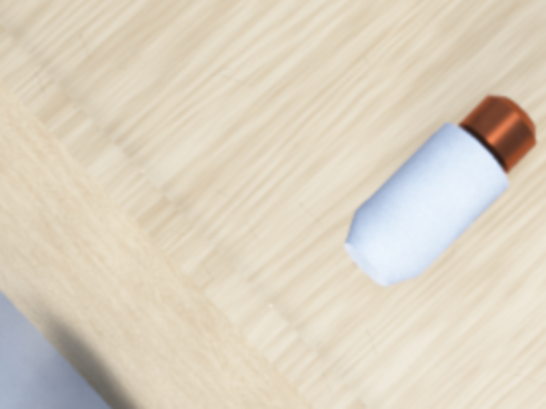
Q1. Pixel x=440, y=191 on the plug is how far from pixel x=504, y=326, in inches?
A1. I get 1.4in.

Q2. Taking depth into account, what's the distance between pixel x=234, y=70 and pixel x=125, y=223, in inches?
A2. It's about 1.8in.

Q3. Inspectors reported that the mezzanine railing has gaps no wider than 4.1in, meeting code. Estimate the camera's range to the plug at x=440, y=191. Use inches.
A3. It's 22.4in away.

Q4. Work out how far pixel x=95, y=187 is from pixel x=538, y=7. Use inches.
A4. It's about 4.4in.

